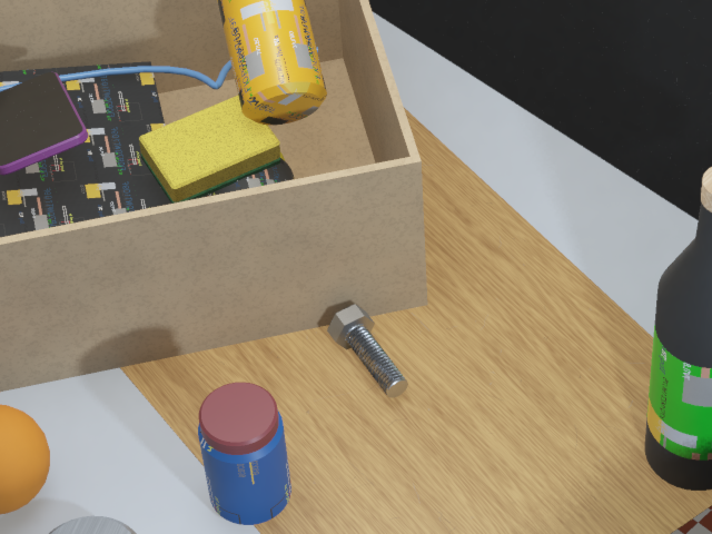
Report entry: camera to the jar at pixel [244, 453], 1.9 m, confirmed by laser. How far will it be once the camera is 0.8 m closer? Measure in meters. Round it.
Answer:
That comes to 1.1 m.
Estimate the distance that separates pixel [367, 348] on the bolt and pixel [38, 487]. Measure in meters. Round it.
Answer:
It comes to 0.3 m.
